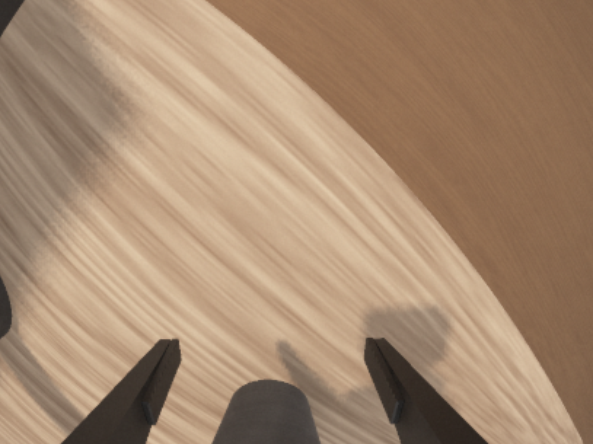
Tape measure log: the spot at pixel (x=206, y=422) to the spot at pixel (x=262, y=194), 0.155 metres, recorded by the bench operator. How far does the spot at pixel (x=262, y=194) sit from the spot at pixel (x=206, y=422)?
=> Straight line: 0.155 metres.
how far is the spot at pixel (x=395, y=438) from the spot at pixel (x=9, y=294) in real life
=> 0.289 metres
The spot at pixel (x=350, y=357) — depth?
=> The camera is 0.174 metres from the spot at pixel (x=350, y=357).
